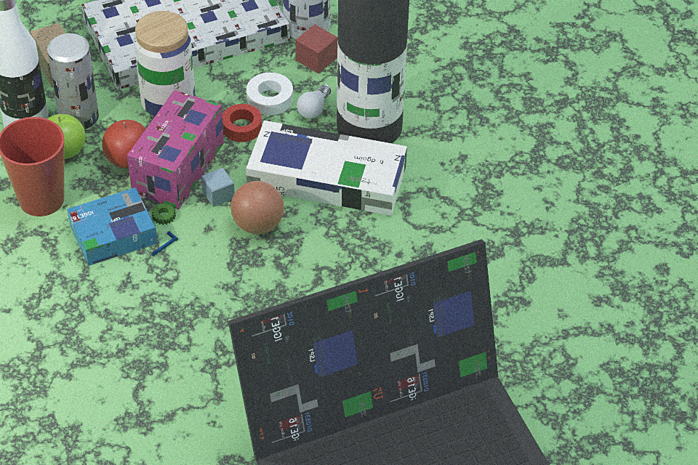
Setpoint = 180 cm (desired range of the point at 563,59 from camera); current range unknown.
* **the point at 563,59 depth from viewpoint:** 233 cm.
